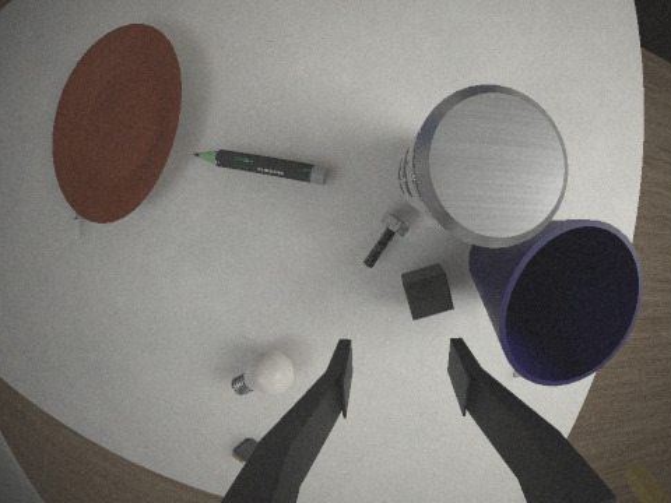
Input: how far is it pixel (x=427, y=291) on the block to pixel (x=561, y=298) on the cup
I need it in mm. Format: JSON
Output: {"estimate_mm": 91}
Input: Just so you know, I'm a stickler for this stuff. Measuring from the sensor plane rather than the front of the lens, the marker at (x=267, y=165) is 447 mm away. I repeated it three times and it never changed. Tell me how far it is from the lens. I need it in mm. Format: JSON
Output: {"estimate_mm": 447}
